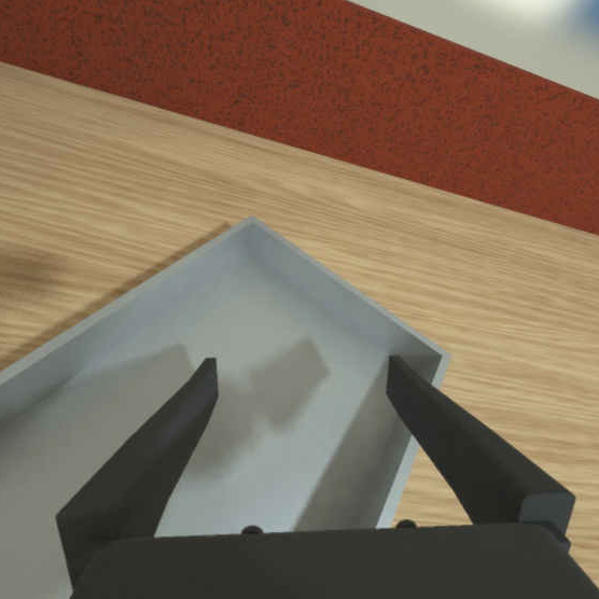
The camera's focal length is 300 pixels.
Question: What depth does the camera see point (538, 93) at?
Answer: ~12.5 inches

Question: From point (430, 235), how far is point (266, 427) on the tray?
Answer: ~10.8 inches

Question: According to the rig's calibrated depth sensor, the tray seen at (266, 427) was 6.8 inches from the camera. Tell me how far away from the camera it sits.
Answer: 6.8 inches

